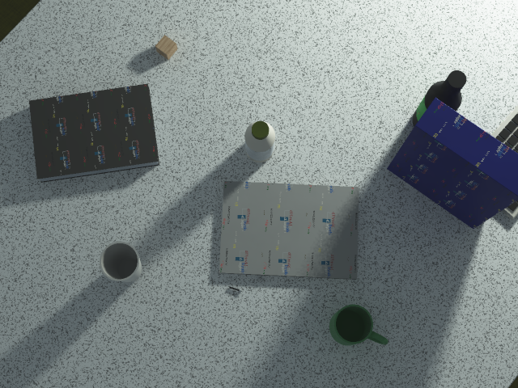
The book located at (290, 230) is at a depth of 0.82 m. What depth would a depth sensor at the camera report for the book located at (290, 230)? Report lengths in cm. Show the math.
Depth: about 82.0 cm (given)
So the depth is 82.0 cm.
